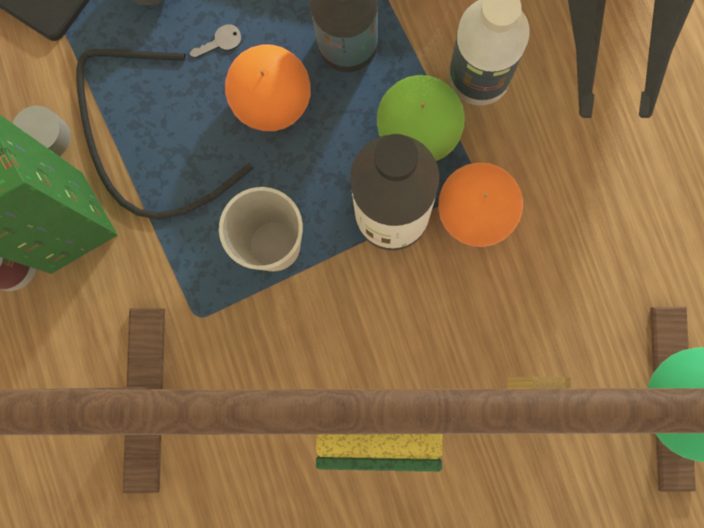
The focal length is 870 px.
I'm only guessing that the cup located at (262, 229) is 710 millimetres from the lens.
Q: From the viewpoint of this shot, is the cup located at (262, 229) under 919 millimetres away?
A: Yep
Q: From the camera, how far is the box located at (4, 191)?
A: Approx. 593 millimetres
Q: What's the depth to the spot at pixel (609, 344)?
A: Approx. 775 millimetres
